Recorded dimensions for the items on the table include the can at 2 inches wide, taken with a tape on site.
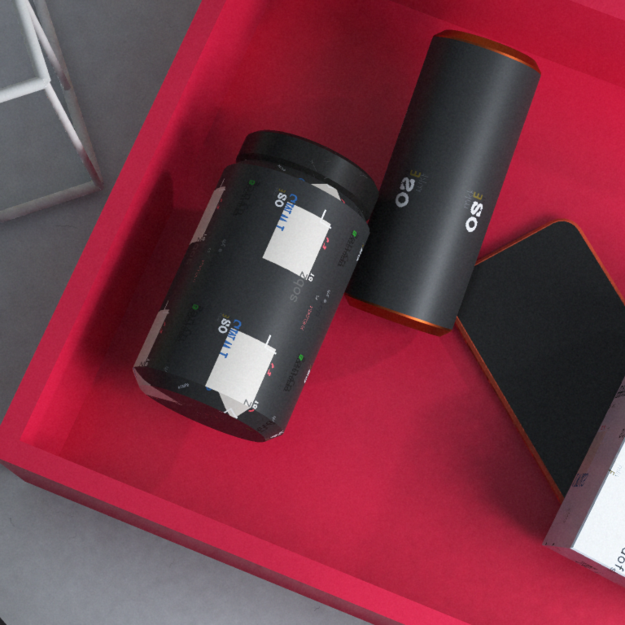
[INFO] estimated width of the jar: 2.7 inches
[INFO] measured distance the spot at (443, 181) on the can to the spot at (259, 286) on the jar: 3.9 inches
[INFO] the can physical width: 2 inches
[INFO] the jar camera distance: 28 inches
